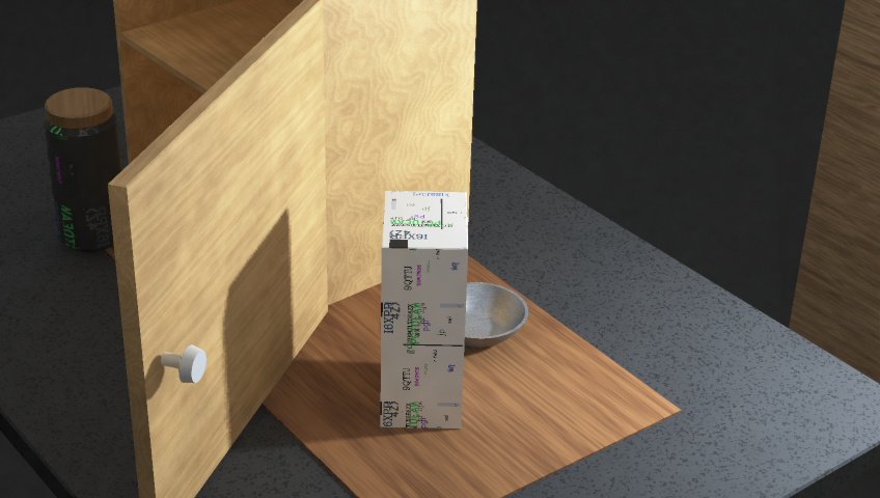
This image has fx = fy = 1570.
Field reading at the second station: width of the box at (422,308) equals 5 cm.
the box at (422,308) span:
15 cm.
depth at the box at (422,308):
93 cm.
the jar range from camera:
110 cm.
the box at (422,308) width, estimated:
5 cm.
